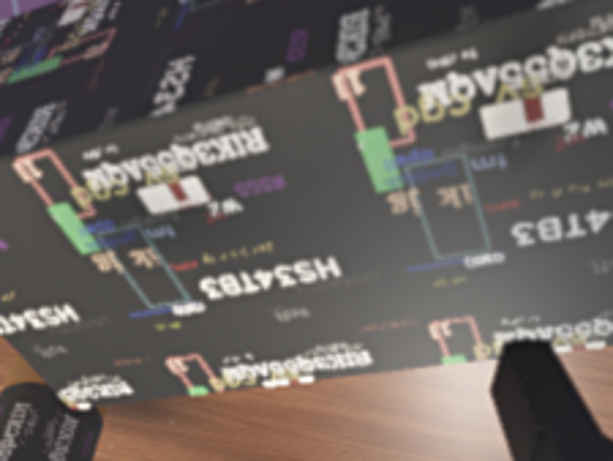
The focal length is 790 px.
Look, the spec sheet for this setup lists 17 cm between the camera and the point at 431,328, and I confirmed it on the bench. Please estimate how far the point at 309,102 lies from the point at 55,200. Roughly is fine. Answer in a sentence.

A straight line from the point at 309,102 to the point at 55,200 would be 6 cm long.

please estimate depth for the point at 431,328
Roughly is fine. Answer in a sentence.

The distance from the camera to the point at 431,328 is 17 cm.

